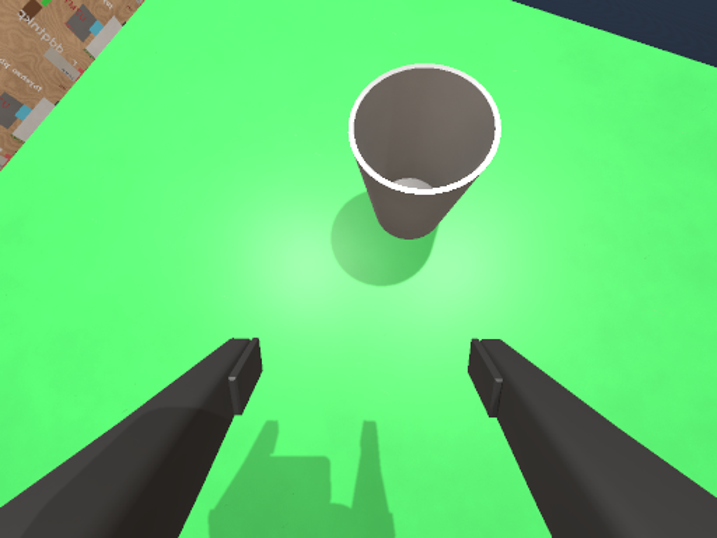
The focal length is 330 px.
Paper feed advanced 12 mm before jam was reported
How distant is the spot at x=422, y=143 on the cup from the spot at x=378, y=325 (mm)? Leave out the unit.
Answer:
145
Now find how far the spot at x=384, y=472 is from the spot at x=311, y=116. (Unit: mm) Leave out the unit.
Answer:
313
